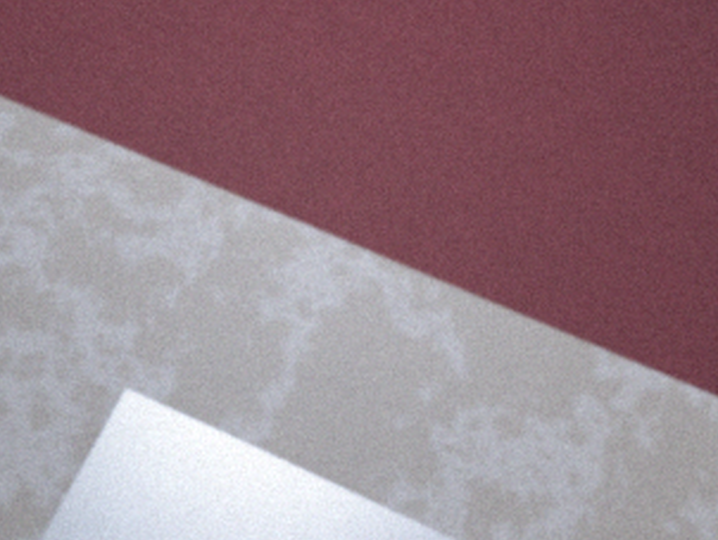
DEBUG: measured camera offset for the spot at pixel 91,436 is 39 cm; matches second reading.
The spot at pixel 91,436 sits 39 cm from the camera.
